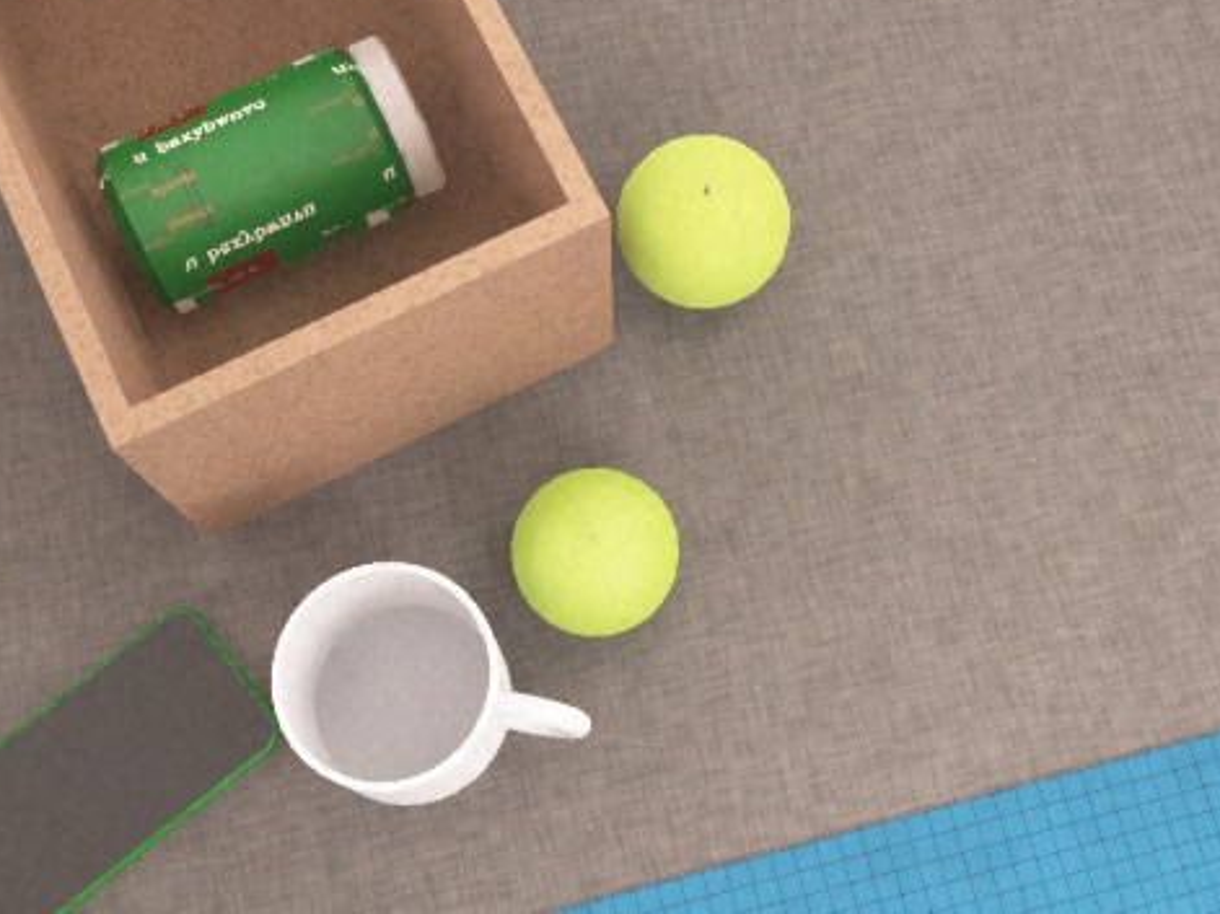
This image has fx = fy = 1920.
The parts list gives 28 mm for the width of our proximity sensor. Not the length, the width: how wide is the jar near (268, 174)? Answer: 78 mm
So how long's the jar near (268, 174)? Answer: 134 mm
